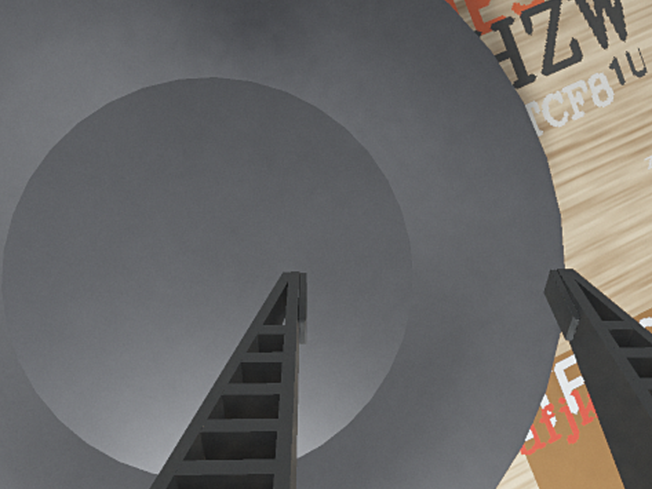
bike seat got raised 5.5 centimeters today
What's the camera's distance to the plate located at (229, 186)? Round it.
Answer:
23 centimeters
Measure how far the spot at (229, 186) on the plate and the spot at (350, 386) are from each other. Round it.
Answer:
9 centimeters
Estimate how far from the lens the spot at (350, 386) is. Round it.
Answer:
24 centimeters
